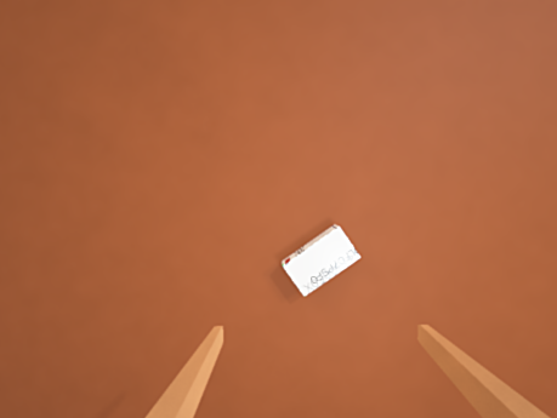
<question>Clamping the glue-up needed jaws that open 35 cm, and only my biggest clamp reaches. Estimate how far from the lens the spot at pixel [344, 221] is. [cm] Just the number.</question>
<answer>35.9</answer>
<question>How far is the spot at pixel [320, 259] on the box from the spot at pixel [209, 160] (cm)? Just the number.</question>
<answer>21.8</answer>
